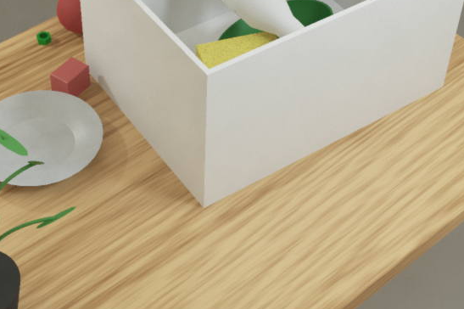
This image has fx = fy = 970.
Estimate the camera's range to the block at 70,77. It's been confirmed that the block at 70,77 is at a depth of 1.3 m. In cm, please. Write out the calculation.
Depth ≈ 130.0 cm (as stated)
So the depth is 130.0 cm.
